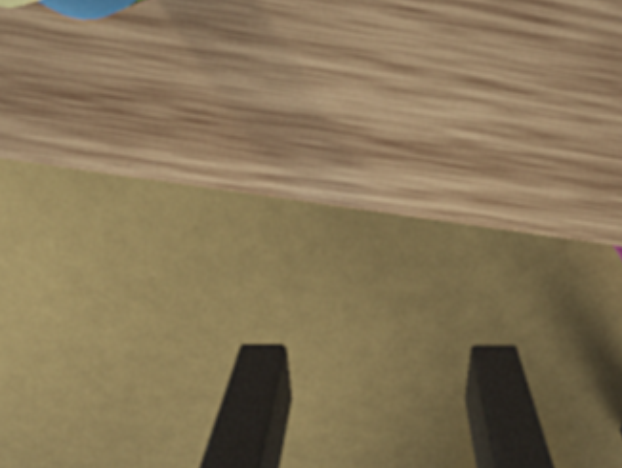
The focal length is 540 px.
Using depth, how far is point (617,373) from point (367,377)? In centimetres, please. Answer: Around 79.6 cm
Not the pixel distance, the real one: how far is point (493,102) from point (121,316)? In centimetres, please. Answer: Around 149.7 cm
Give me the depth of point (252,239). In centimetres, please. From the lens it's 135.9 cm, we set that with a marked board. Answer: 135.9 cm
